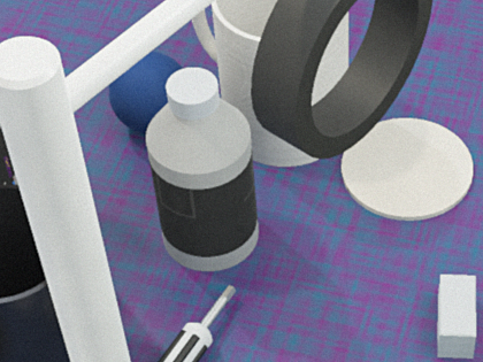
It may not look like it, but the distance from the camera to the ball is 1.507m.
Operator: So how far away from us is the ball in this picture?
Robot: 1.507m
